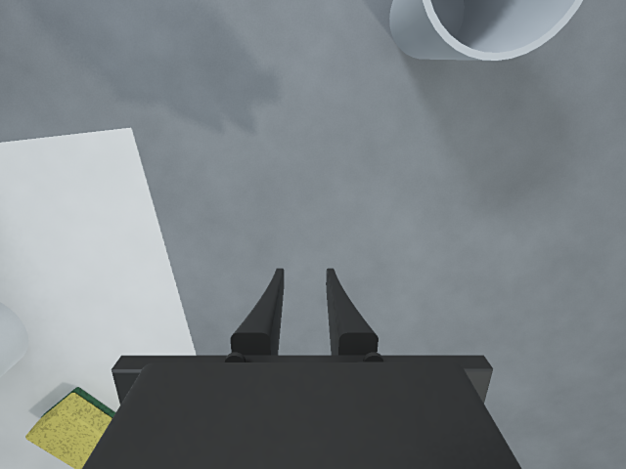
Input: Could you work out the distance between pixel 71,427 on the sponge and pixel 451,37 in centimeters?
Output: ~41.2 cm
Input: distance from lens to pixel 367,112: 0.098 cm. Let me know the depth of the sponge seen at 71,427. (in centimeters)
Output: ~31 cm
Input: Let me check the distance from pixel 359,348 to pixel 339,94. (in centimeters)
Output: ~19.8 cm
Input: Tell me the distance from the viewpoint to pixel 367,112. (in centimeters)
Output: Roughly 24.6 cm. The 0.098 cm figure must have the wrong number or unit.
